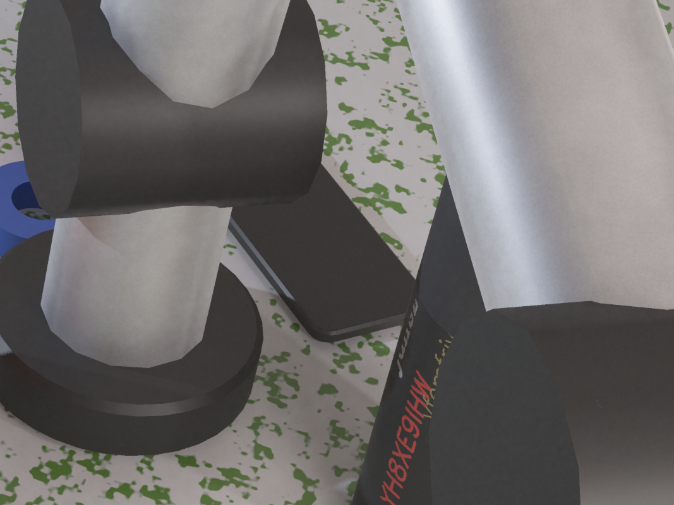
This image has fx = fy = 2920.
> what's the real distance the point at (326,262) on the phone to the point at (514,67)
637 mm
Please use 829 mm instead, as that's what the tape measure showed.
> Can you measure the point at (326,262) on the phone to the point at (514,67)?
829 mm
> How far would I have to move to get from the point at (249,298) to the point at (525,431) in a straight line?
825 mm
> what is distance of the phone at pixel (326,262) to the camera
2032 mm
